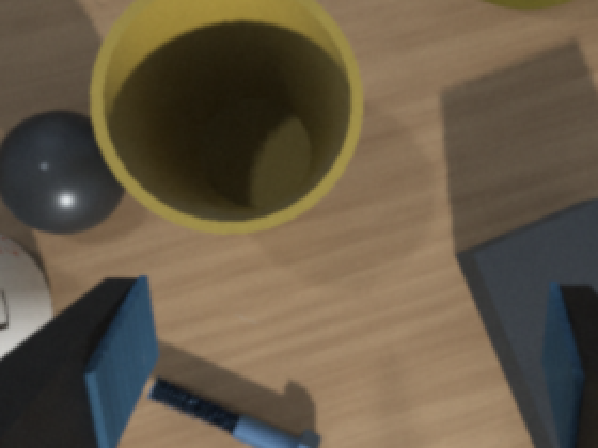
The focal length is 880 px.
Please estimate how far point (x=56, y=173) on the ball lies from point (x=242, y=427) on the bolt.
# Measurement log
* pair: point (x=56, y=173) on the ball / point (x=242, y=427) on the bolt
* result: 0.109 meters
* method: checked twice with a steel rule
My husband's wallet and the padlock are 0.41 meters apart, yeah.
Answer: 0.109 meters
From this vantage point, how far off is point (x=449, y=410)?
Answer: 0.332 meters
